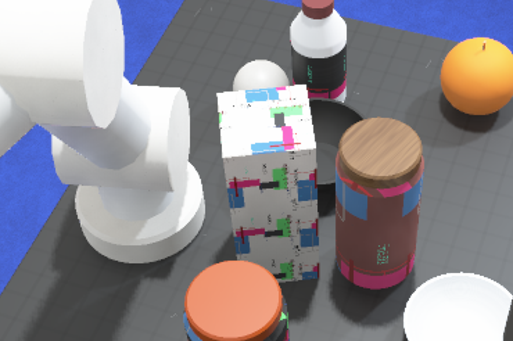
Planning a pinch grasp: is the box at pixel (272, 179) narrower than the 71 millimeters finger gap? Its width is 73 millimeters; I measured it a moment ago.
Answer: No.
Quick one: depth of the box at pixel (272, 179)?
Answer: It's 827 millimeters away.
